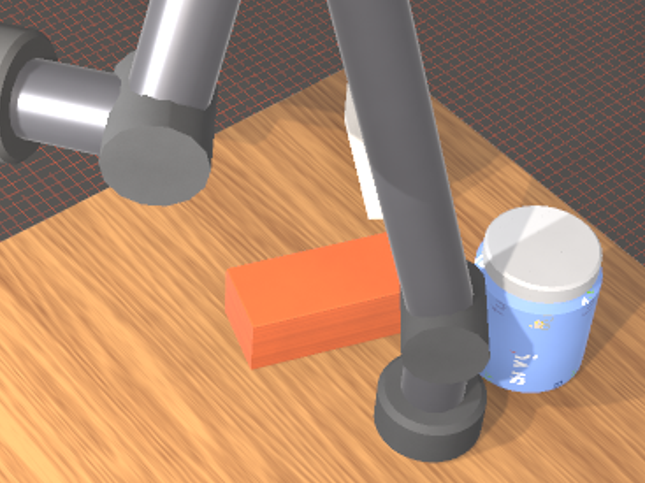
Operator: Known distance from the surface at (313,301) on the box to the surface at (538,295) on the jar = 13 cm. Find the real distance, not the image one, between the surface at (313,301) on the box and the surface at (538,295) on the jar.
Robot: 13 cm.
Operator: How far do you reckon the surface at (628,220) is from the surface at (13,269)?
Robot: Roughly 105.1 cm.
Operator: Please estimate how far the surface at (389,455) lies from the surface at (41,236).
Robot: Roughly 25.9 cm.
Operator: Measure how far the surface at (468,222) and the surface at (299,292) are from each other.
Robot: Roughly 15 cm.
